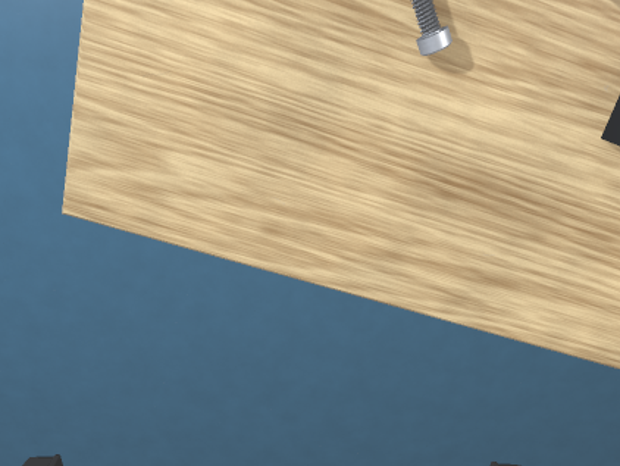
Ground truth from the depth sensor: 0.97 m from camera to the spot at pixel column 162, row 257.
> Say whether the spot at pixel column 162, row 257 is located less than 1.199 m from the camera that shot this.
Yes.
